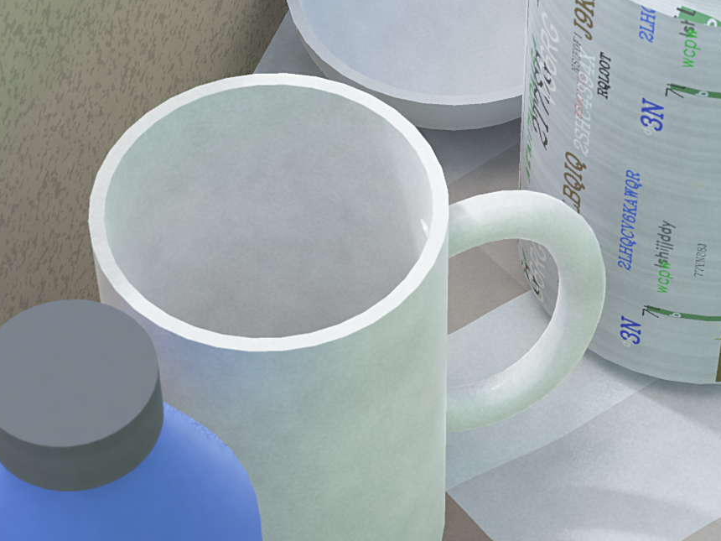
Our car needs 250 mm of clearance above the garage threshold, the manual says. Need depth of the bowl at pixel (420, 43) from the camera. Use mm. About 704 mm.
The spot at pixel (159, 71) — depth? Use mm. About 635 mm.
